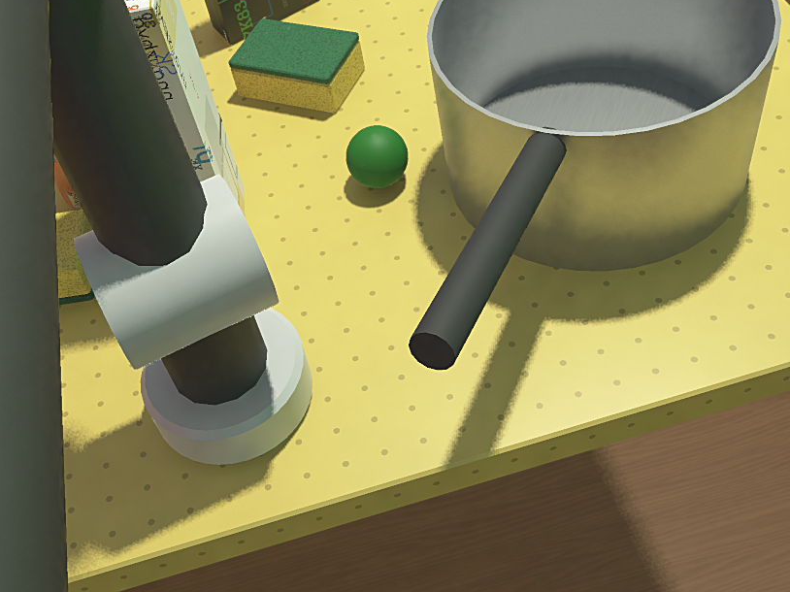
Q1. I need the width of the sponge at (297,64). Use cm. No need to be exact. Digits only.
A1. 6

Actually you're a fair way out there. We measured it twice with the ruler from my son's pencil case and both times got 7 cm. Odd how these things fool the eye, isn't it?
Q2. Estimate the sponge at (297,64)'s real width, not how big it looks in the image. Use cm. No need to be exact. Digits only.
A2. 7

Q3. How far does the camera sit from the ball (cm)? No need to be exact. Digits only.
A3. 72

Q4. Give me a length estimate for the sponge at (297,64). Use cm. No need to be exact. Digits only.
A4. 11

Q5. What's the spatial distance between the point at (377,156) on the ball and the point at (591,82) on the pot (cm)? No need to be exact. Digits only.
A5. 19

